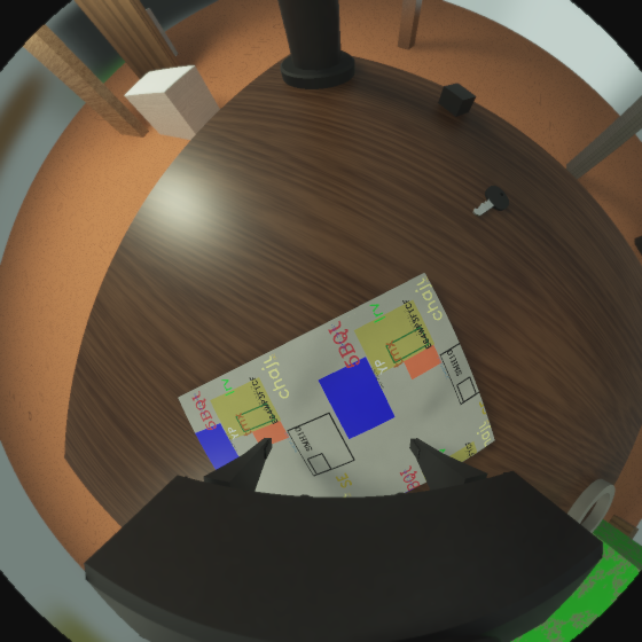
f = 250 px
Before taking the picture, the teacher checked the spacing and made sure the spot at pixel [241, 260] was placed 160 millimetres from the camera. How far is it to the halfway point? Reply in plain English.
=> It works out to 80 millimetres.
